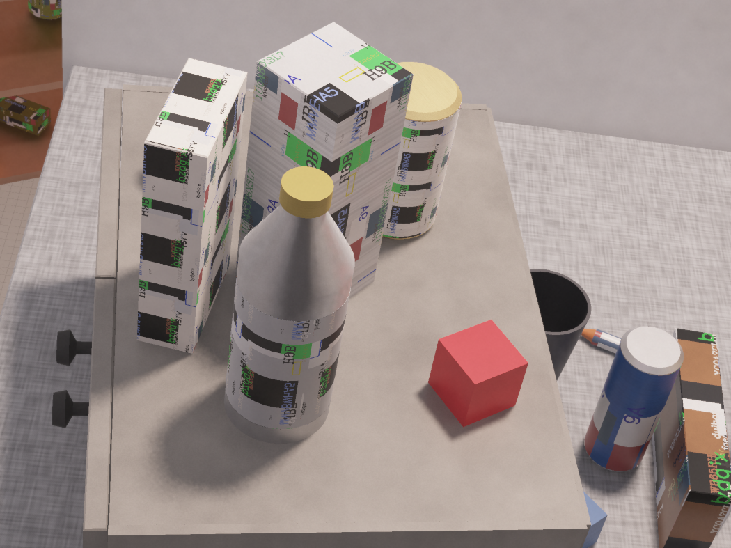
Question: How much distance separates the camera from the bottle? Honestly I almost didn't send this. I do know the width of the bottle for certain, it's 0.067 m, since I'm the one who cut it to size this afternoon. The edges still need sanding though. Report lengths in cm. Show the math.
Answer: True size ≈ 6.7 cm (given)
Opposite edges: (234, 298), (346, 311)
Size in pixels = √((346 − 234)² + (311 − 298)²) = 113 px
Focal length ≈ 1470 px
Distance = focal length × true size ÷ size in pixels = 1470 × 6.7 ÷ 113 = 87.2 cm
